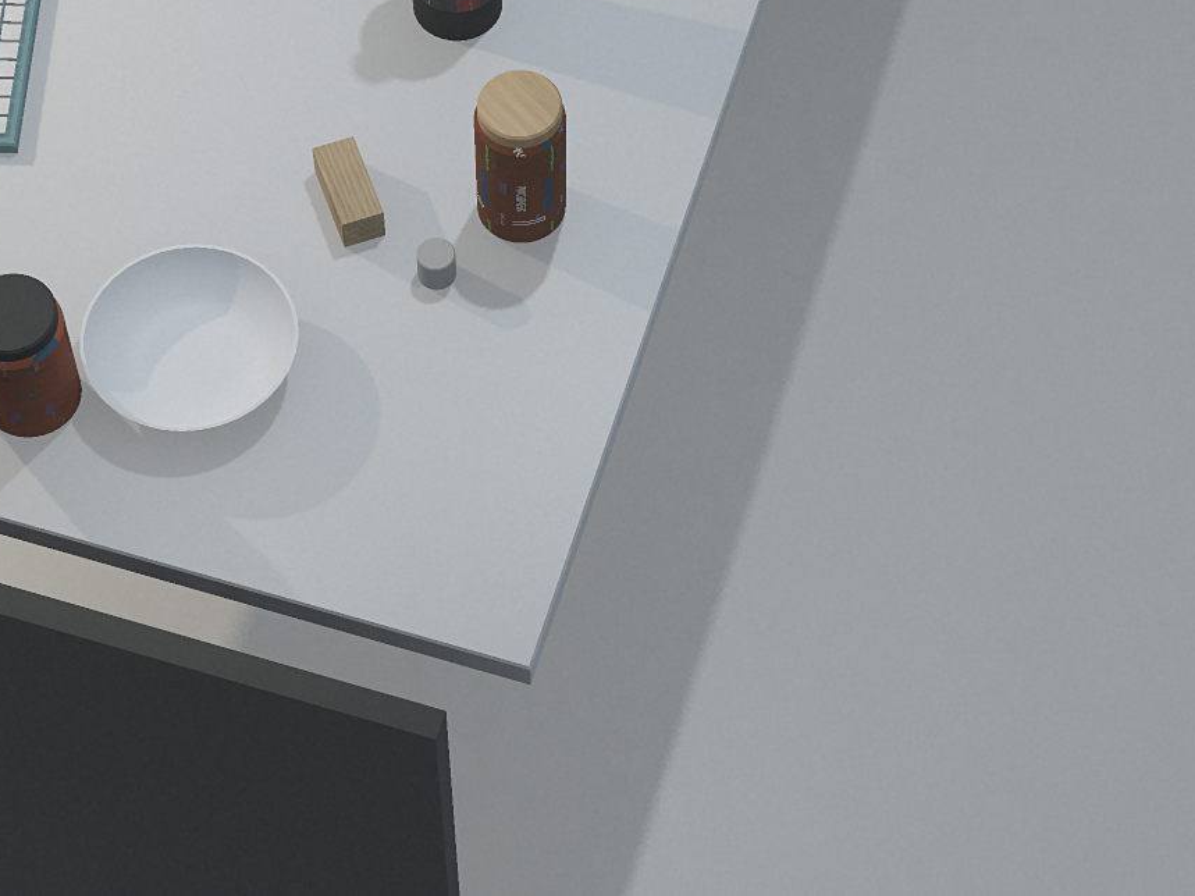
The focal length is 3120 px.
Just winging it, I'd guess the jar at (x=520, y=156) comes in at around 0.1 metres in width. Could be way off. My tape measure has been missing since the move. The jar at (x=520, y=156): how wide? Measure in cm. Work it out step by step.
Distance ≈ 243.7 cm
Edge pixels: (476, 156), (565, 156)
Apparent span = 565 - 476 = 89 px
Real span = distance × apparent span / focal length = 243.7 × 89 / 3120 = 7.0 cm
